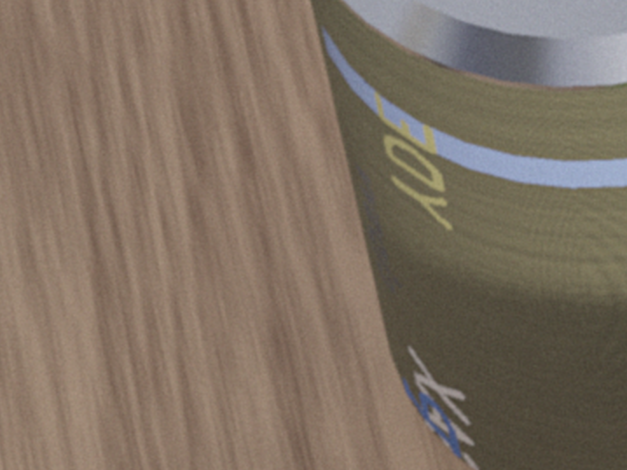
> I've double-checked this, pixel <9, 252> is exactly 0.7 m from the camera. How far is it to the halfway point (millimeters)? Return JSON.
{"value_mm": 350}
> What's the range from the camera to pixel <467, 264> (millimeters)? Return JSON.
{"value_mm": 601}
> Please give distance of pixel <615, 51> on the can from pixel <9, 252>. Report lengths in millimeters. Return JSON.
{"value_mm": 176}
